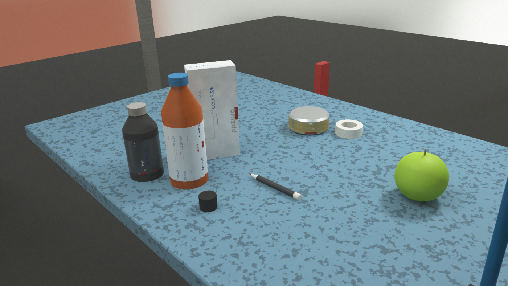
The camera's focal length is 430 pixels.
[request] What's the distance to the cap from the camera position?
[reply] 0.628 metres.
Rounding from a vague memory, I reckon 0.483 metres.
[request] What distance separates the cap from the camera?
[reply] 0.628 metres.
